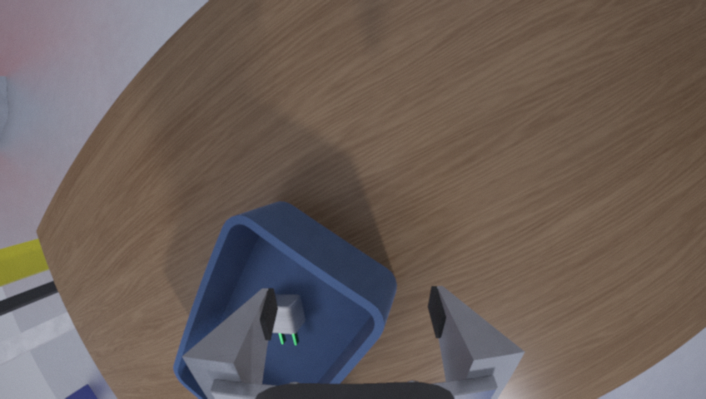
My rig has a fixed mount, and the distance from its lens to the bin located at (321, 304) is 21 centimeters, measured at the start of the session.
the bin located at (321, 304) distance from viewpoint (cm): 21
